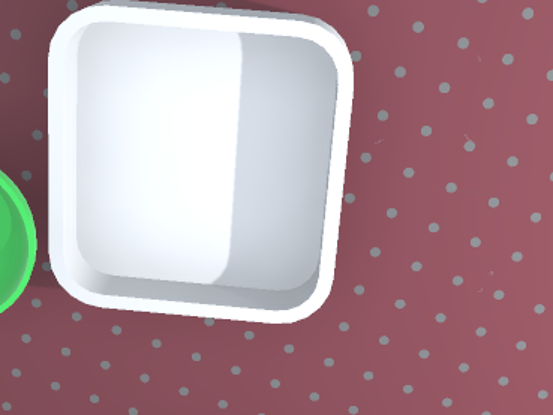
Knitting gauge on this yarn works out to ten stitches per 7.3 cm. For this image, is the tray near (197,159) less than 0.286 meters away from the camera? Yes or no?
no
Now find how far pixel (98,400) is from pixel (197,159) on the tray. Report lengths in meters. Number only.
0.152
